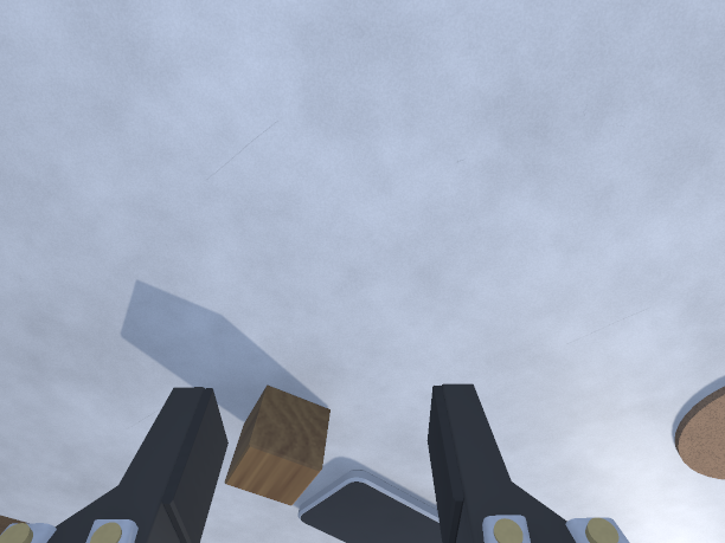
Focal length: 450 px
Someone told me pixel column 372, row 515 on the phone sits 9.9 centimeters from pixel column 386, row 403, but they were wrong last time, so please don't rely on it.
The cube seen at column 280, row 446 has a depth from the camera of 22.3 centimeters.
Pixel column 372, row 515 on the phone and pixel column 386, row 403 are 10.1 centimeters apart.
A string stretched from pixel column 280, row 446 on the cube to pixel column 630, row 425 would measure 19.3 centimeters.
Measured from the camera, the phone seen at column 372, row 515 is 30 centimeters away.
